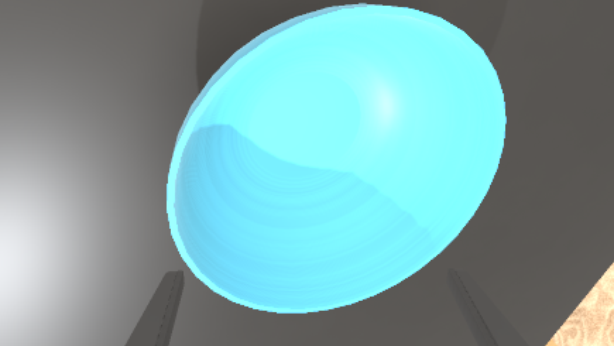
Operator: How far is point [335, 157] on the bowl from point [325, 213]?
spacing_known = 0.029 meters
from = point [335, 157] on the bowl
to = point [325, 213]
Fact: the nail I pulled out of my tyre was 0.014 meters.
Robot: 0.029 meters.
